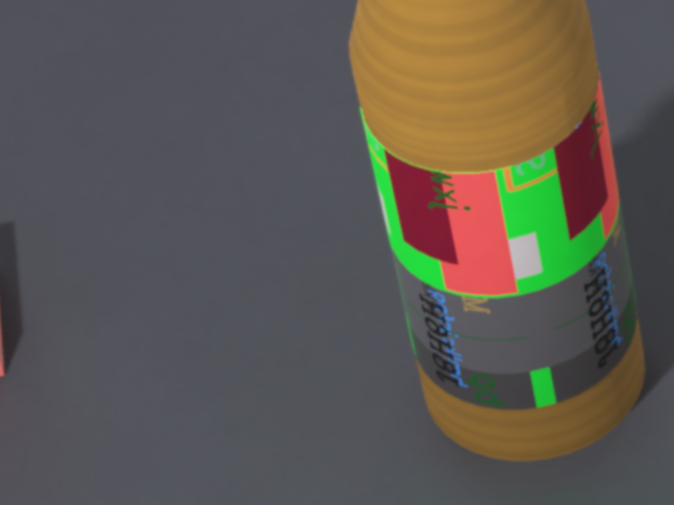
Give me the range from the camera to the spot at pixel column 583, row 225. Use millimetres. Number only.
747
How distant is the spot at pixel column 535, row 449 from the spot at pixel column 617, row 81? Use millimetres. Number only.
101
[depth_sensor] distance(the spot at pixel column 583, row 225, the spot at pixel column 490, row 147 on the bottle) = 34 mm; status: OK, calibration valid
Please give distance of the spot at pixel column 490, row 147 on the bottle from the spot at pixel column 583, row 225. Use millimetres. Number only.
34
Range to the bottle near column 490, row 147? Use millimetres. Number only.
762
